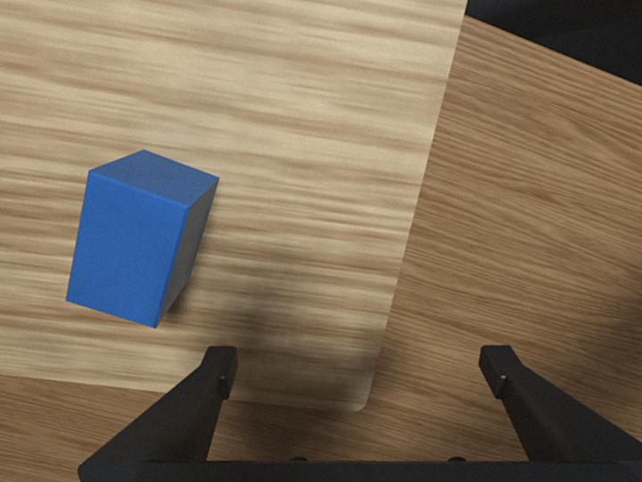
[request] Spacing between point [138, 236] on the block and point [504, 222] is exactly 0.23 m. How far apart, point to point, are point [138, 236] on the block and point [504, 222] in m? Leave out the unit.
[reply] 0.23
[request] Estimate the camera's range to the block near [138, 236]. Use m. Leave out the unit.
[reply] 0.2
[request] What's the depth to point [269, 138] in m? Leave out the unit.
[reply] 0.249
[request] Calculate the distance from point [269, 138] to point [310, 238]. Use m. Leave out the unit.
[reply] 0.072
